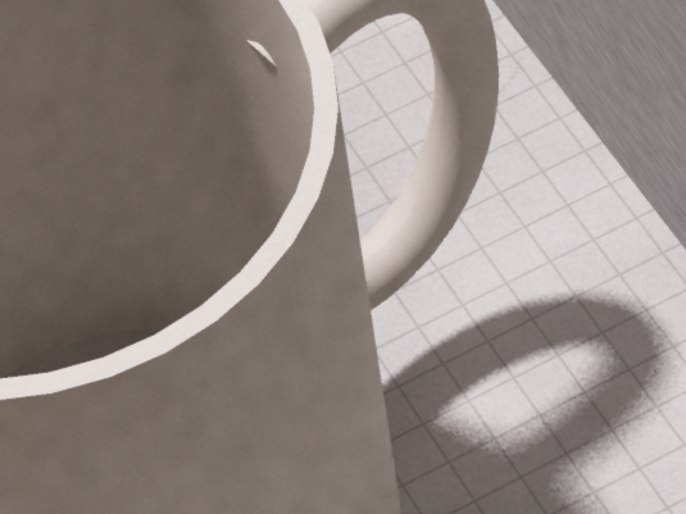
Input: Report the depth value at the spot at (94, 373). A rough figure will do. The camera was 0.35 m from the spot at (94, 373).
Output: 0.35 m.
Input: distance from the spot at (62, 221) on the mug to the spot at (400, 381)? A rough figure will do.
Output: Roughly 0.06 m.
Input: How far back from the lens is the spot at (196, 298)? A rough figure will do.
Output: Roughly 0.47 m.
